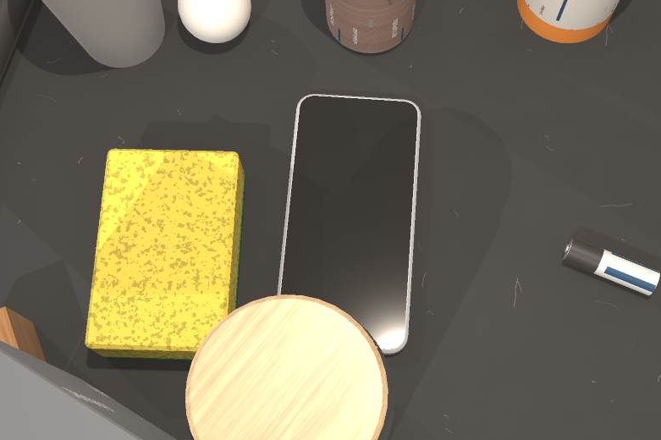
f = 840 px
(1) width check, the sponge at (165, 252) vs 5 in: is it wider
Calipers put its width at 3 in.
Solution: No.
